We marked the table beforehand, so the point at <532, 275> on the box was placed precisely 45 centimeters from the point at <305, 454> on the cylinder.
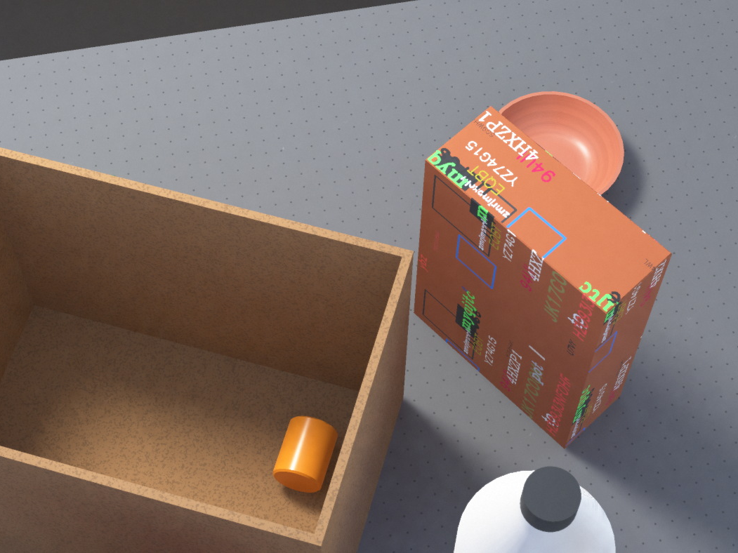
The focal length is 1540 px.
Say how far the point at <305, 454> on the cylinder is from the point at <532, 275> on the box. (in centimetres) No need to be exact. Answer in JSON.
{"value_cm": 45}
